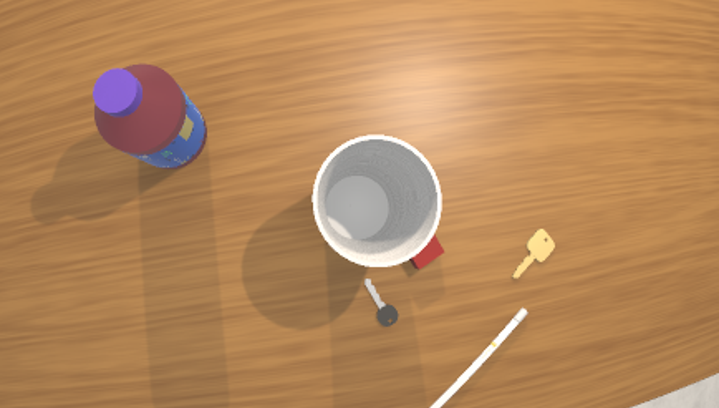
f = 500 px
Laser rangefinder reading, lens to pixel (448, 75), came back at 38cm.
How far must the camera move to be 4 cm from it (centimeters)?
34 cm
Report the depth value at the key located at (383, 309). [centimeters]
36.1 cm
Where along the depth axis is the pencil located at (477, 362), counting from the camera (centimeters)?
36.6 cm
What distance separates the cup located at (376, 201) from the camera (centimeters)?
36.4 cm
